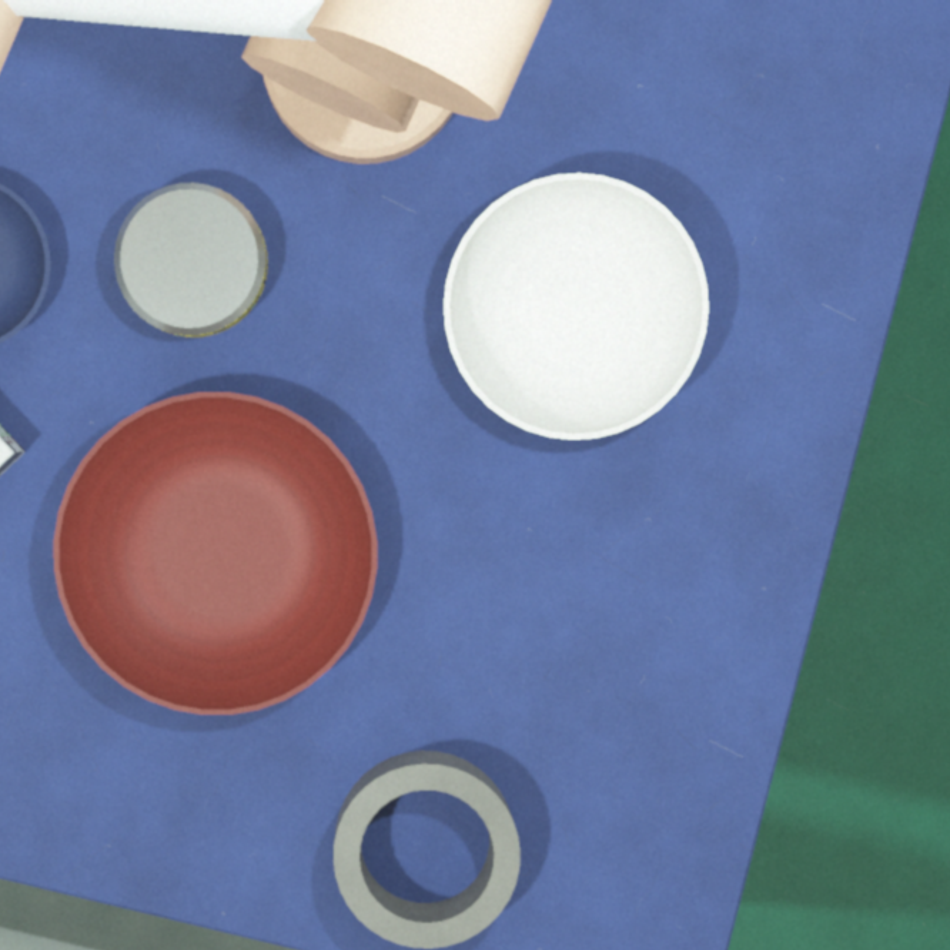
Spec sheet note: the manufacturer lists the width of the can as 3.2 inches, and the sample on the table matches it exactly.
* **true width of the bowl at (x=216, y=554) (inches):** 6.7
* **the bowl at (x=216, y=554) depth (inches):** 44
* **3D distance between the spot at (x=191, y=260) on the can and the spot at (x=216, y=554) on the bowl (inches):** 6.3
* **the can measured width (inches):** 3.2
